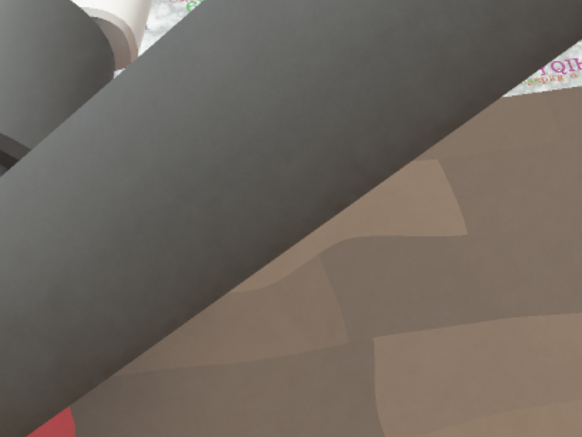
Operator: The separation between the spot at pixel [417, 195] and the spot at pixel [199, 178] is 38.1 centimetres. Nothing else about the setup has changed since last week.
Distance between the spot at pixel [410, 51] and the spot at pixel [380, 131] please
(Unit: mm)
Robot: 26 millimeters.
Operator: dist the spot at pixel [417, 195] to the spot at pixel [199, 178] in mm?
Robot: 381 millimeters.
